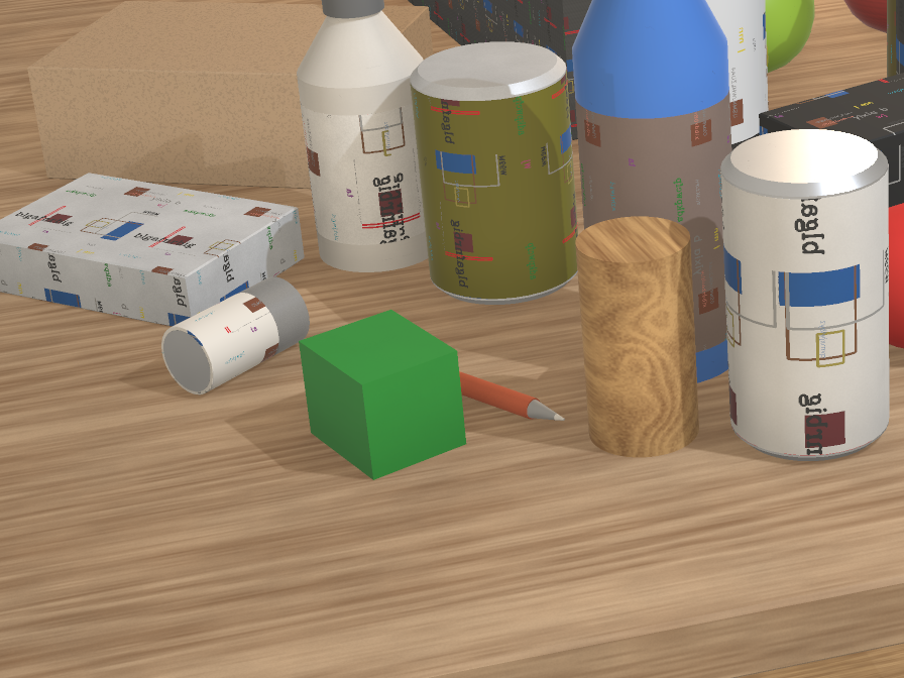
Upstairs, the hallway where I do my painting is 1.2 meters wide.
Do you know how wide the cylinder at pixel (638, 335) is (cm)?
4.5 cm.
